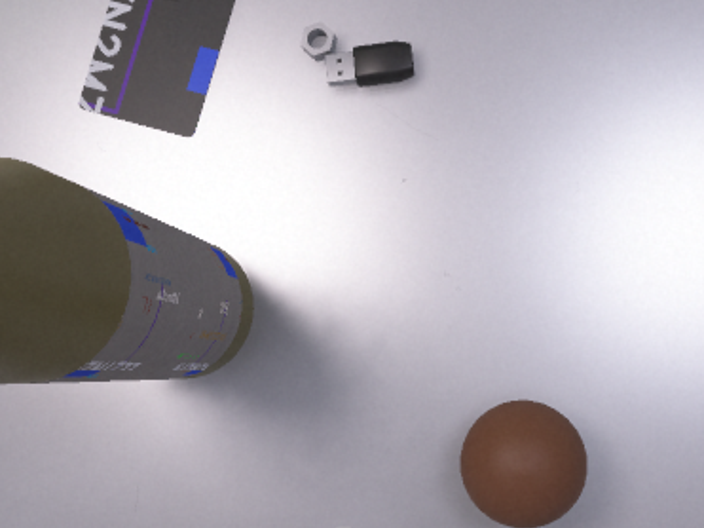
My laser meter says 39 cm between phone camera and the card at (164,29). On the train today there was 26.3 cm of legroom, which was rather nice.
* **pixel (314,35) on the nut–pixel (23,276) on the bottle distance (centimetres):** 21.1
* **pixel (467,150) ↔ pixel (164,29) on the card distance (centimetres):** 16.1
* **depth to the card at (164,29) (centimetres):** 39
